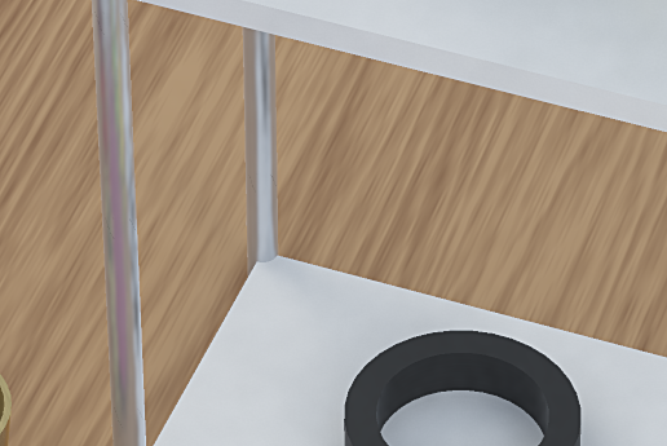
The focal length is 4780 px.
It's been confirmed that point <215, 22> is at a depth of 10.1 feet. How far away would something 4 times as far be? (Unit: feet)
40.4 feet
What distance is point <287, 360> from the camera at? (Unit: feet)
9.3 feet
